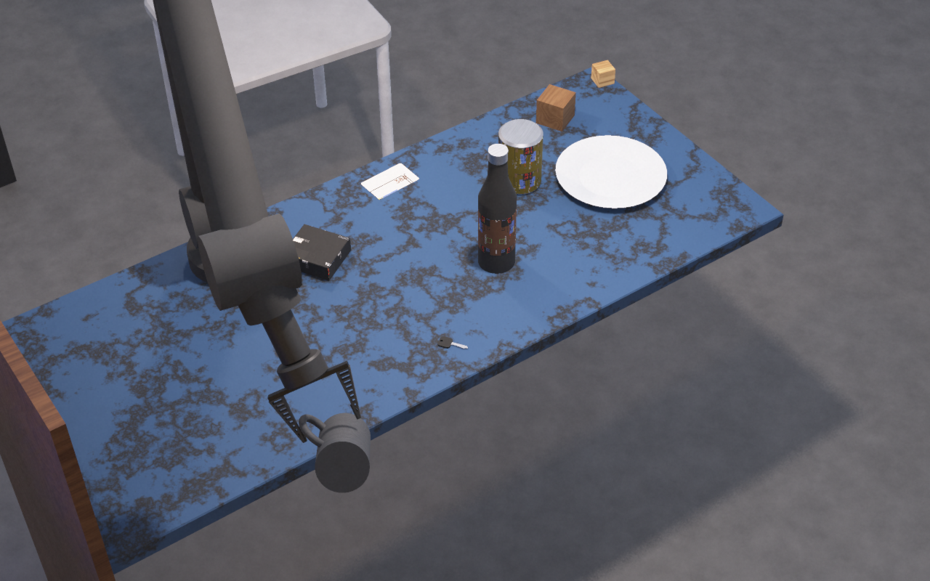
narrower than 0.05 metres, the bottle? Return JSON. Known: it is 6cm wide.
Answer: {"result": false}
